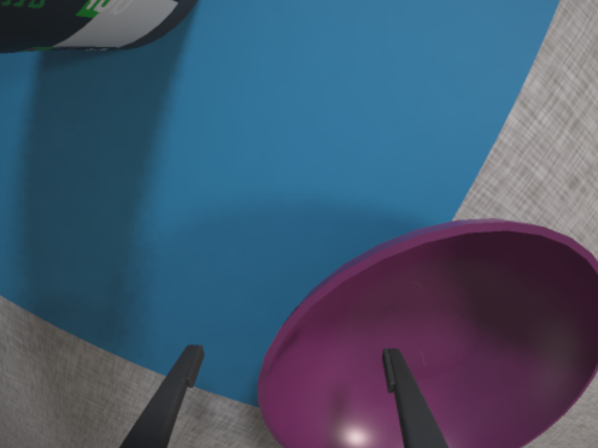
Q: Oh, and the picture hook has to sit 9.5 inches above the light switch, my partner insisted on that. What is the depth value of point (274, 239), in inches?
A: 6.2
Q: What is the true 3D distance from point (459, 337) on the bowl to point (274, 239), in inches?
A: 4.2
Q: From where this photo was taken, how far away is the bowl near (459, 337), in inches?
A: 6.7
